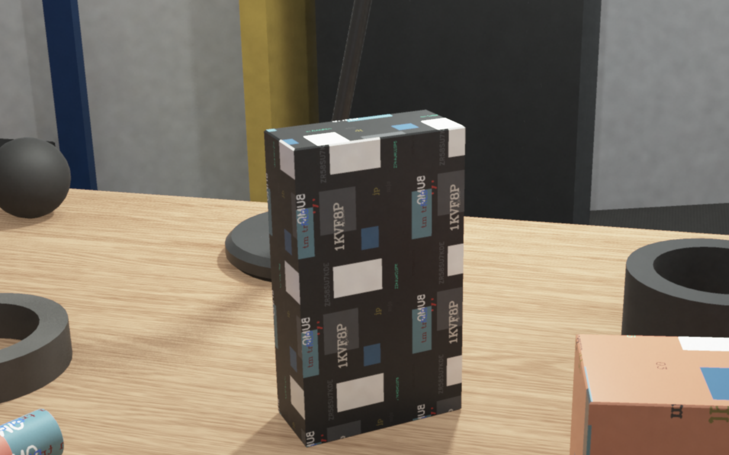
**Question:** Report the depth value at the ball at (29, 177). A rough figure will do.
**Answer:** Approx. 86 centimetres

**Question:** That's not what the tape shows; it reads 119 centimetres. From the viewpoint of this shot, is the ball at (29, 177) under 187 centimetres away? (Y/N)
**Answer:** Y

